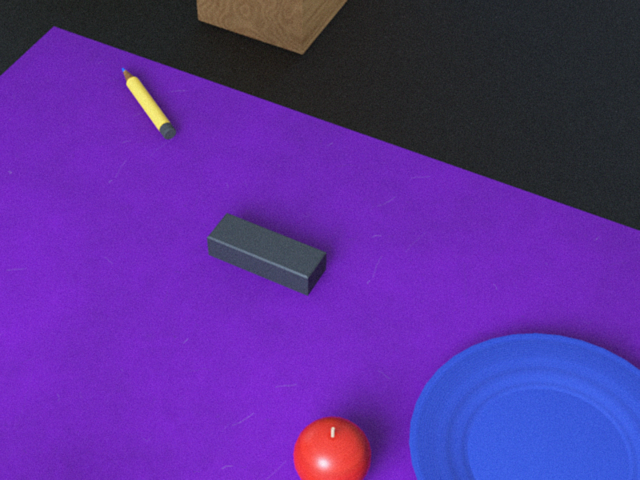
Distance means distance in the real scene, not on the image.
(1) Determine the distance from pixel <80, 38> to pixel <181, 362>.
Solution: roughly 467 mm
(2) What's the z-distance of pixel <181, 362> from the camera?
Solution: roughly 1005 mm
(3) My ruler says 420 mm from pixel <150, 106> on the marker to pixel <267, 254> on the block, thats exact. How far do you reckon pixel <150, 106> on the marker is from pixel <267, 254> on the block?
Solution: 420 mm
